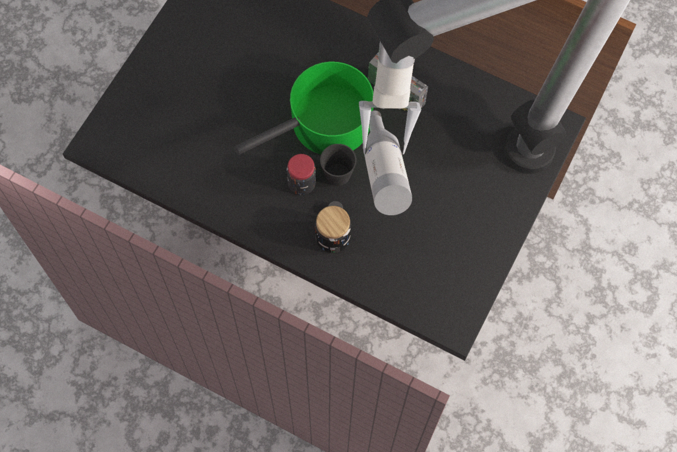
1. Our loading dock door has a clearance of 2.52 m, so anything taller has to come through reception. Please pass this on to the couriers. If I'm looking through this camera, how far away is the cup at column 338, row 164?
approx. 2.79 m
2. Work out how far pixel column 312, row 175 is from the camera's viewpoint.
approx. 2.69 m
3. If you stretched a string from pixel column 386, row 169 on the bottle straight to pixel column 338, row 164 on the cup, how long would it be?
approx. 0.5 m
